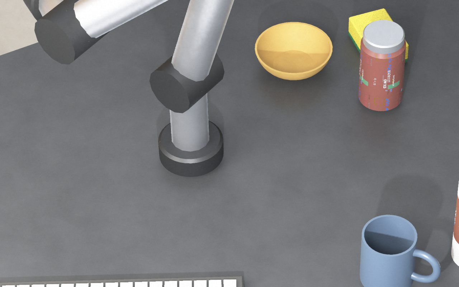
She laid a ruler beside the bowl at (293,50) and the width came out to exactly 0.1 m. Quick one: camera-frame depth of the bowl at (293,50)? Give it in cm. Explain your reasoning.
Physical size = 10.0 cm (from the question)
Edge pixels: (255, 51), (332, 51)
Size in pixels = 332 - 255 = 77 px
Focal length ~ 1680 px
Depth = focal length * physical size / size in pixels = 1680 * 10.0 / 77 = 218.2 cm
